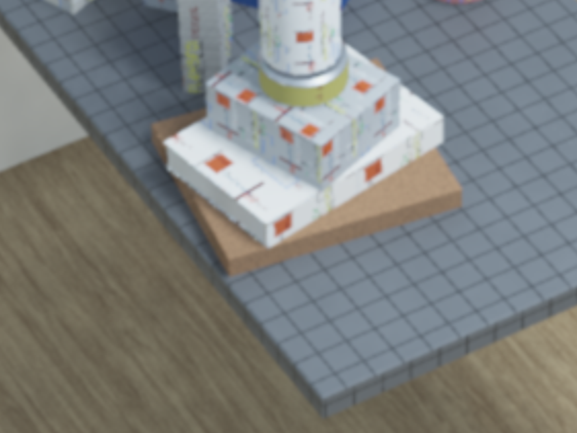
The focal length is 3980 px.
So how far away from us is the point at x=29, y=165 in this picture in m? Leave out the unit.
4.82
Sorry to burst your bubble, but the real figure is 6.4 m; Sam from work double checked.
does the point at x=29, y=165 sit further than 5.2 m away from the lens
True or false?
true
